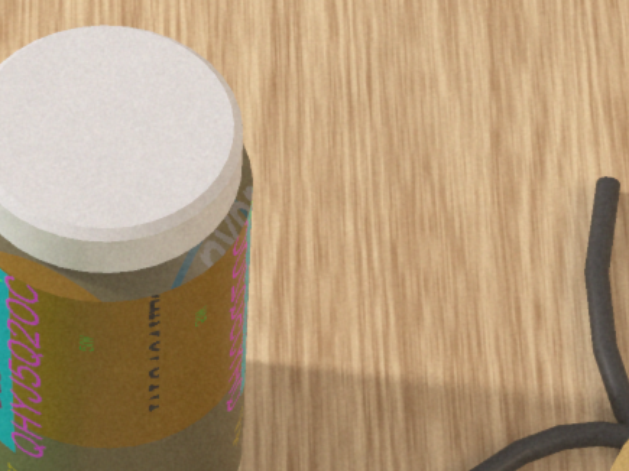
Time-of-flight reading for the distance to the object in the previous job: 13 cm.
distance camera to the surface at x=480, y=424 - 97 cm
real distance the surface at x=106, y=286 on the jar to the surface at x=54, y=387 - 4 cm
